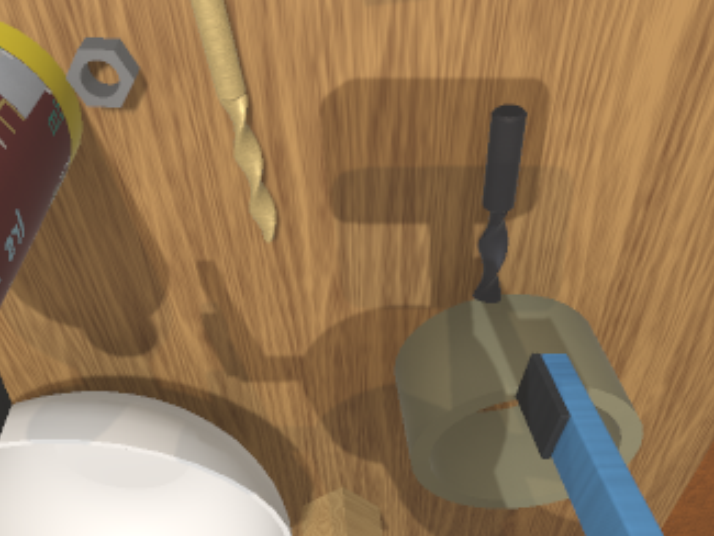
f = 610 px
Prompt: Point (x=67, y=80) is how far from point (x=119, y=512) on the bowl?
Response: 282 mm

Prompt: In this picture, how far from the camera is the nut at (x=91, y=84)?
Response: 188 mm

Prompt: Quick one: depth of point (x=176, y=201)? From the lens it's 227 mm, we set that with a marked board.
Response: 227 mm

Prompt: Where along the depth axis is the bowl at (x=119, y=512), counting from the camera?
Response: 359 mm

